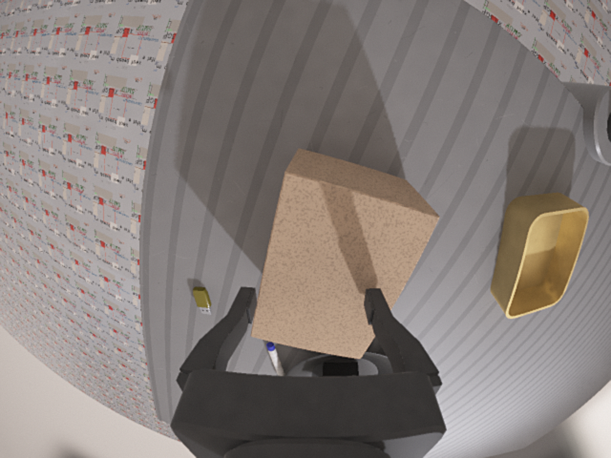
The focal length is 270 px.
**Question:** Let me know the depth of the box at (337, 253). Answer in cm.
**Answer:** 16 centimeters.

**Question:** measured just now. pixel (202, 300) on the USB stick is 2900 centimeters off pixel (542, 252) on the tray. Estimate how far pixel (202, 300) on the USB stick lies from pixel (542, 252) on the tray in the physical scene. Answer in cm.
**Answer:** I think there's been a mix-up: it looks like 39.3 centimeters, not 2900 centimeters.

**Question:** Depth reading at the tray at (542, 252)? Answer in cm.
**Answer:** 22.9 centimeters.

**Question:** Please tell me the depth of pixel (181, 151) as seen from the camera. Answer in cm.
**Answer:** 21.5 centimeters.

